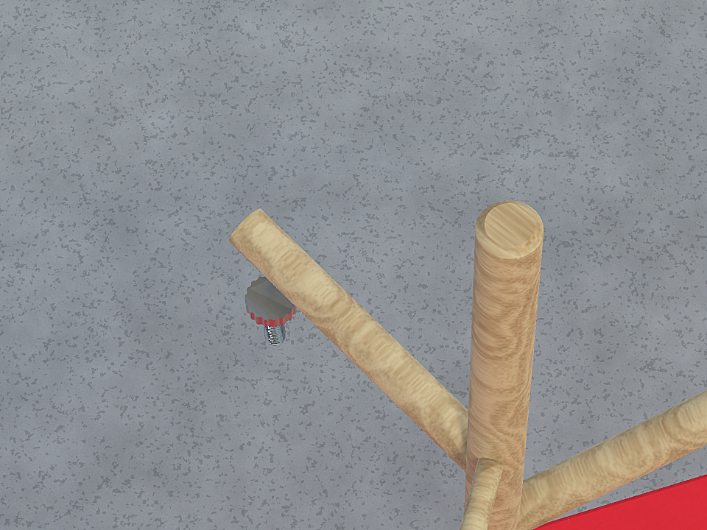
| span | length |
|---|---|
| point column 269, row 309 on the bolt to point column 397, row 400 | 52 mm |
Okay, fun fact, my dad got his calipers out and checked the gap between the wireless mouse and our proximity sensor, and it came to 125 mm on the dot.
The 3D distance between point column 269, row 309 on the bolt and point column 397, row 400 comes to 52 mm.
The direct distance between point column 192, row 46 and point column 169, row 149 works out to 106 mm.
